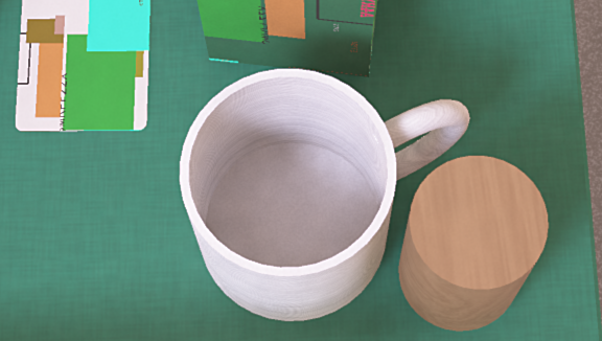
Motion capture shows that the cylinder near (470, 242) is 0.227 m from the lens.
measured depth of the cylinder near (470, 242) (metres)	0.227
